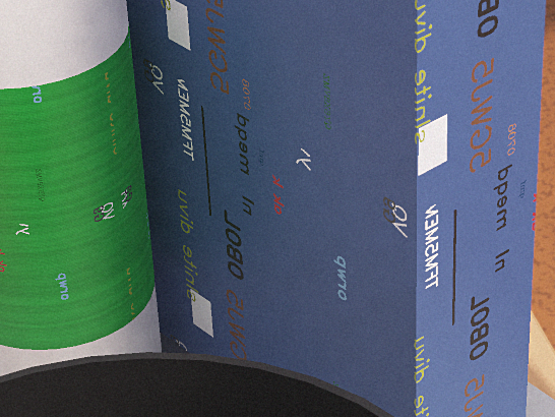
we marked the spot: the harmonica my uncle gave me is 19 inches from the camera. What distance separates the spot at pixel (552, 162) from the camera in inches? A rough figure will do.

It's about 90 inches away.

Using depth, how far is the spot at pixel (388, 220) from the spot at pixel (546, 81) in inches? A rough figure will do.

Straight line: 74 inches.

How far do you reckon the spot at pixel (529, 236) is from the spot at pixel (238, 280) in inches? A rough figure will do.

5 inches or so.

